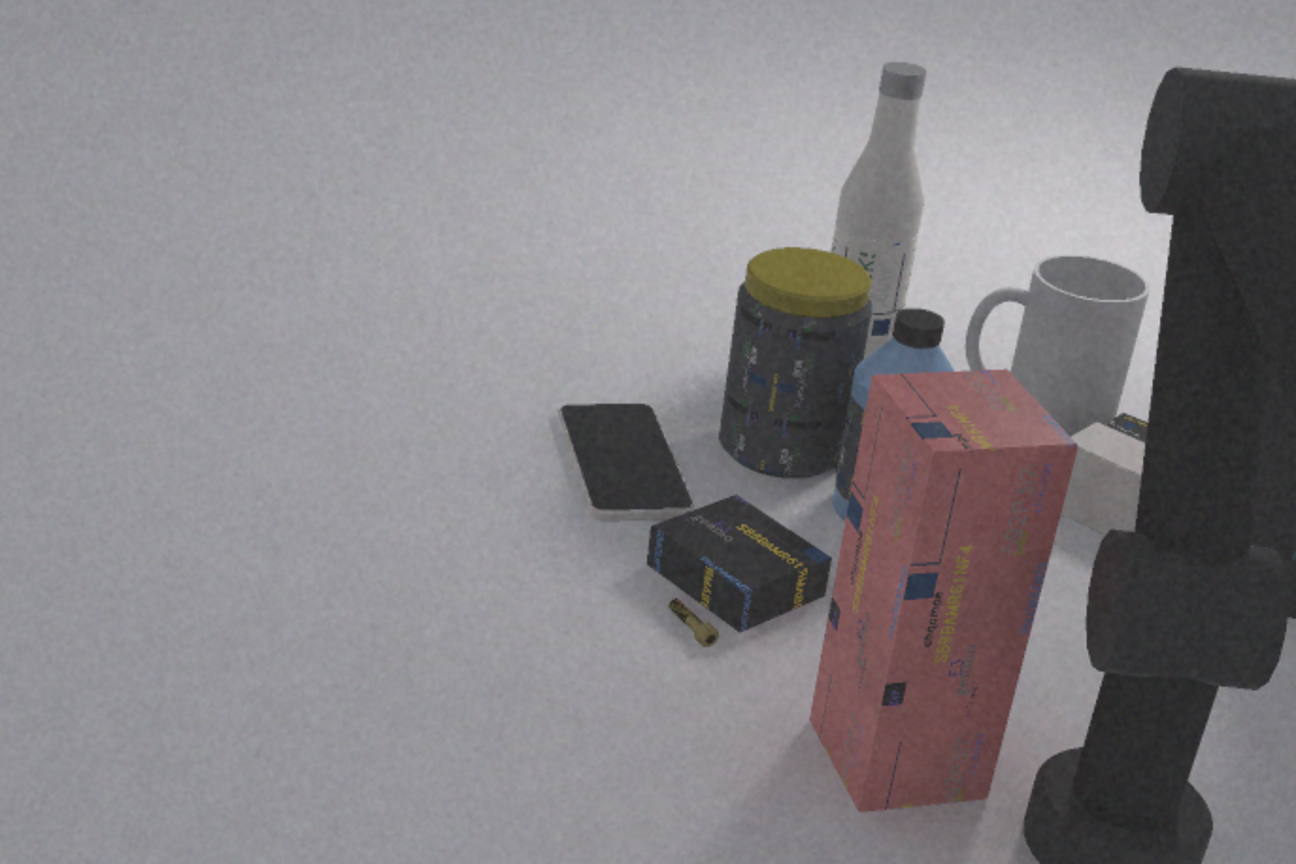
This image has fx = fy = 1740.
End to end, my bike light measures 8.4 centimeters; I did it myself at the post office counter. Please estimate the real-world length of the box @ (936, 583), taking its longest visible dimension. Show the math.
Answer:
Distance from the camera ≈ 86.1 cm
Edges: (903, 806), (982, 370)
Size in the image = √((982 − 903)² + (806 − 370)²) = 443 px
Actual size = distance from the camera × size in the image ÷ focal length = 86.1 × 443 ÷ 1740 = 21.9 cm
